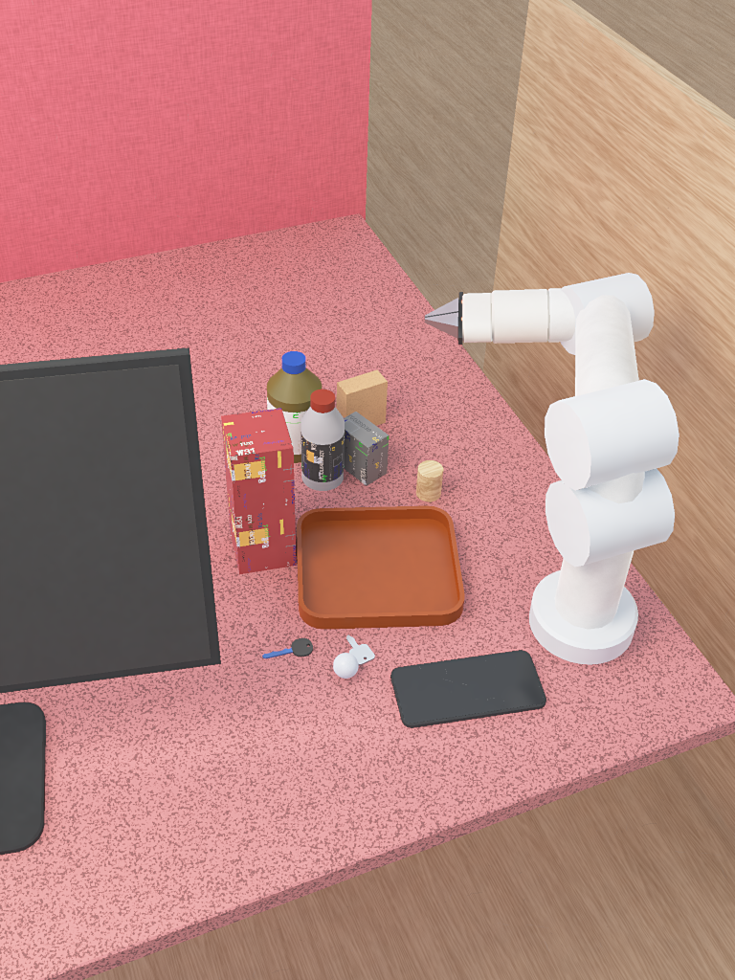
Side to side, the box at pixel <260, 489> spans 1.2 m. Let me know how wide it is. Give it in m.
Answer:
I think there's been a mix-up: it looks like 0.07 m, not 1.2 m.
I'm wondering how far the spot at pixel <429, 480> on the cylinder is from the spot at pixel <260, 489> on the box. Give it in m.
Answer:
0.25 m.
